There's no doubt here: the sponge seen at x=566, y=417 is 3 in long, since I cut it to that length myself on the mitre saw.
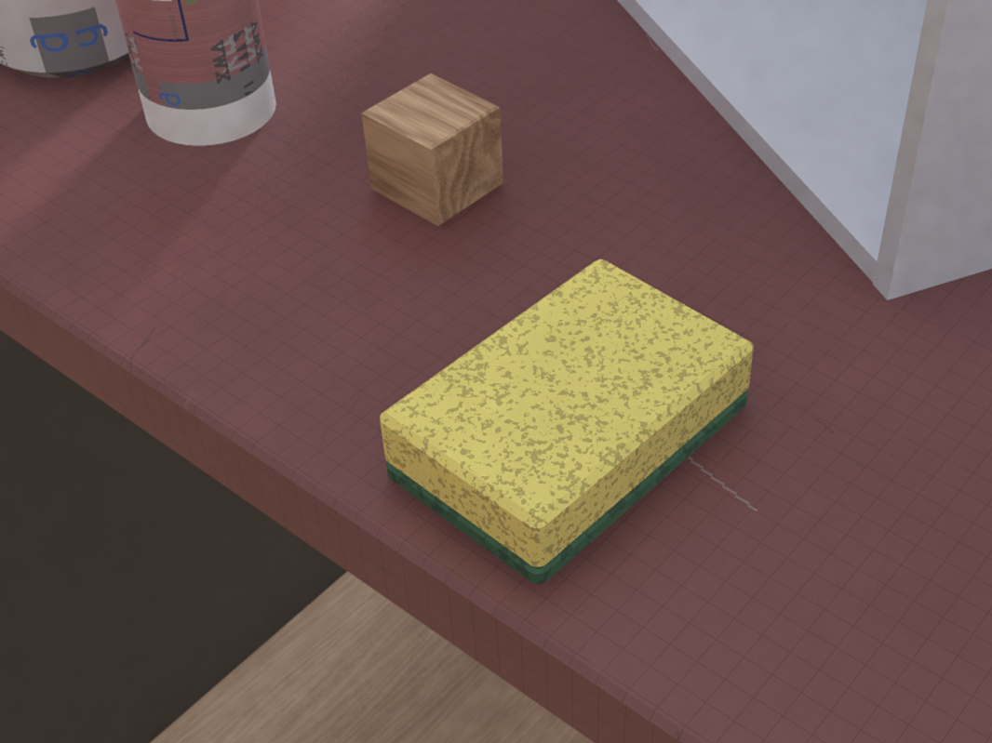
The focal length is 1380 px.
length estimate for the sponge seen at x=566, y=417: 3 in
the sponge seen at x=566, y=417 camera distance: 12 in
